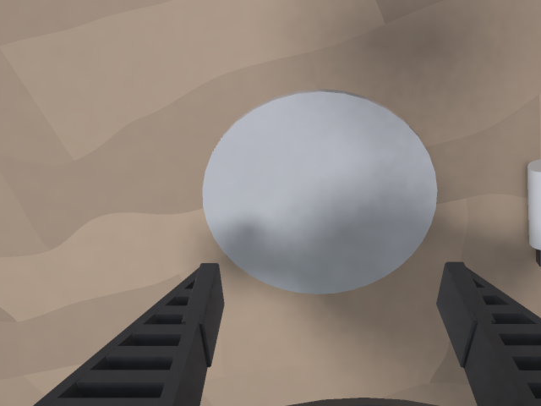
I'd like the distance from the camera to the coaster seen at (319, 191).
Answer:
179 mm
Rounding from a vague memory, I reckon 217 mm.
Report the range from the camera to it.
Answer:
179 mm
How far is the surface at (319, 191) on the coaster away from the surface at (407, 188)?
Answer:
37 mm
